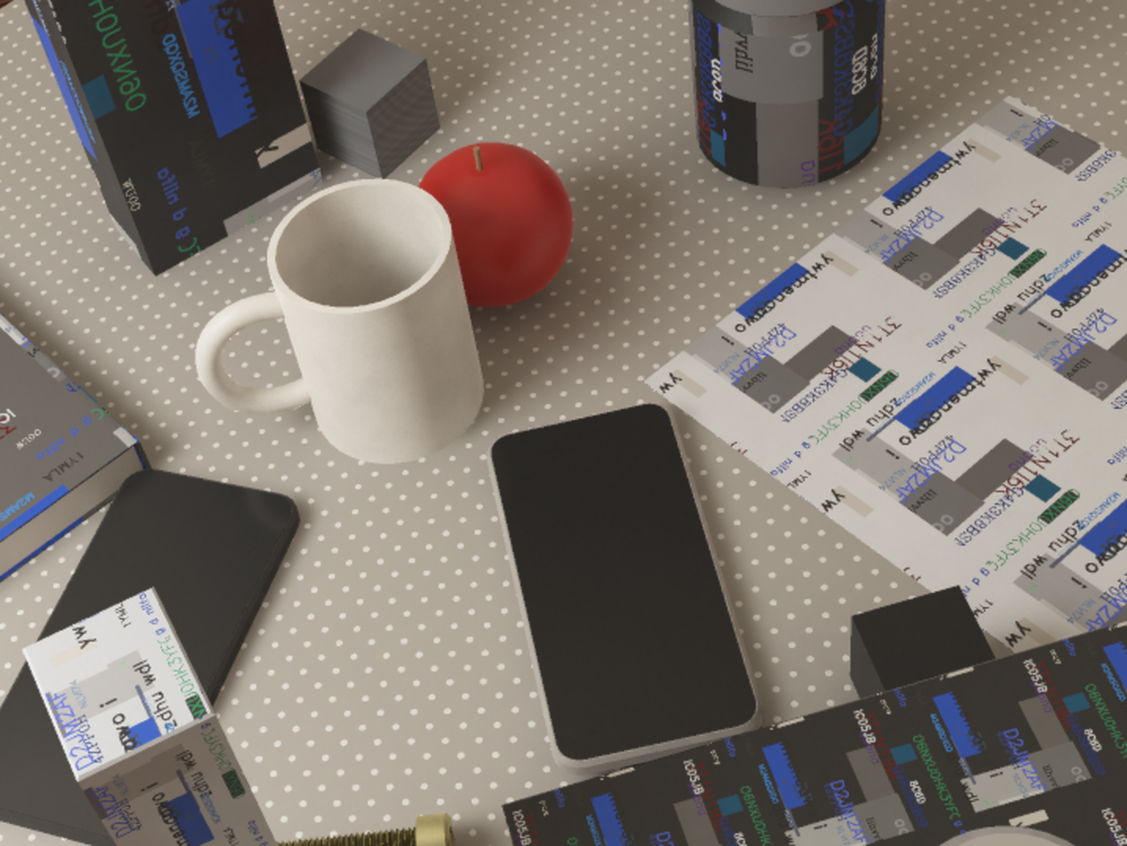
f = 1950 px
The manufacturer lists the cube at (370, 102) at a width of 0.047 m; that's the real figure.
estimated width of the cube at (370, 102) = 0.047 m.
